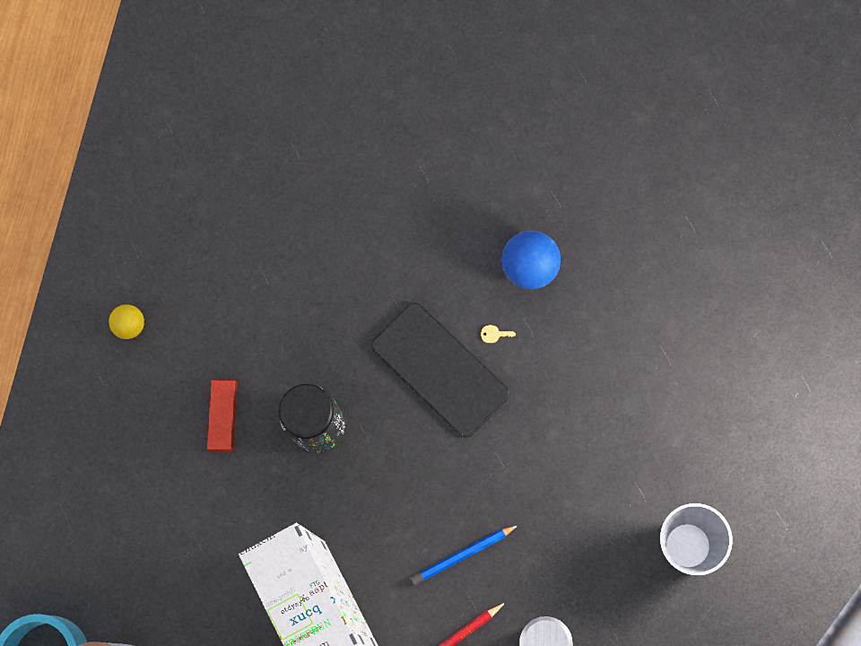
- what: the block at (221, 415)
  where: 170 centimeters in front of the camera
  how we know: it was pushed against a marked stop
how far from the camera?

170 centimeters

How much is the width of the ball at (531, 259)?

6 centimeters

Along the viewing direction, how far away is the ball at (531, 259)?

167 centimeters

